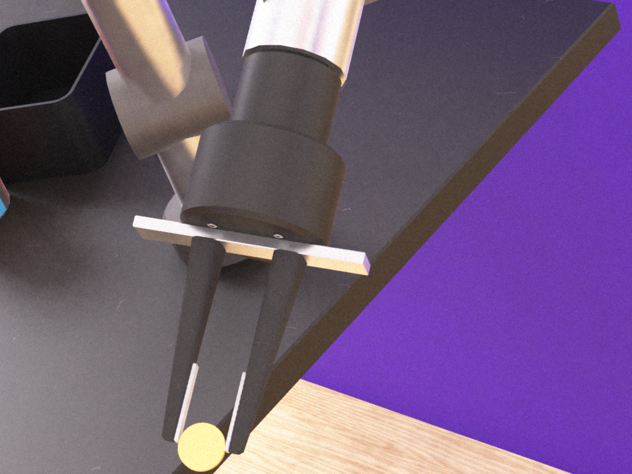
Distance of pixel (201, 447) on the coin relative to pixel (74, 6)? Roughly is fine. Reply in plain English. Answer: 41 inches or so.
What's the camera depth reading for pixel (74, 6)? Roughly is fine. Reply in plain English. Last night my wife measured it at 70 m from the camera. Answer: 70 m can't be right. It looks like about 70 inches.
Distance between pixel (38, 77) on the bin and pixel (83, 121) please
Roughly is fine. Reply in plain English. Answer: Estimated: 7 inches.
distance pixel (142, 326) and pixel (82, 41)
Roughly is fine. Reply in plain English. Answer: Around 15 inches.
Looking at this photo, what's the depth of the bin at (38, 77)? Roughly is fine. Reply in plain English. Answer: Approximately 64 inches.
